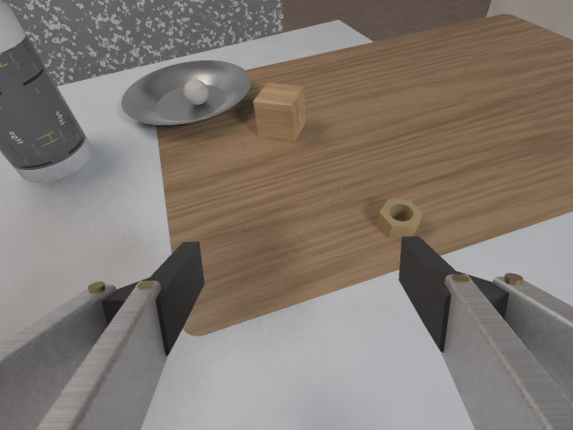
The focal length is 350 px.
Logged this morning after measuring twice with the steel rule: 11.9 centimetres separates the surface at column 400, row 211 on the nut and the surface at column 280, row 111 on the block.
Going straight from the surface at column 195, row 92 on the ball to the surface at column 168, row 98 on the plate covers 4.6 centimetres.
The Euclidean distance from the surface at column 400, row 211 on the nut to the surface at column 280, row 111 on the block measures 11.9 centimetres.
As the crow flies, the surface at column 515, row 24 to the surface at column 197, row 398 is 50.5 centimetres.
